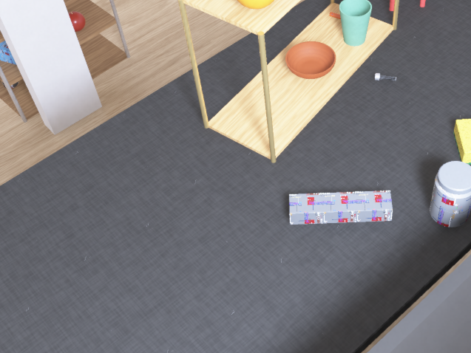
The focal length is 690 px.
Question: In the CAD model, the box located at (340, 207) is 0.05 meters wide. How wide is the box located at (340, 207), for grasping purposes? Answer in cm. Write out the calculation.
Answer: Physical size ≈ 5.0 cm, as given
So the width is 5.0 cm.
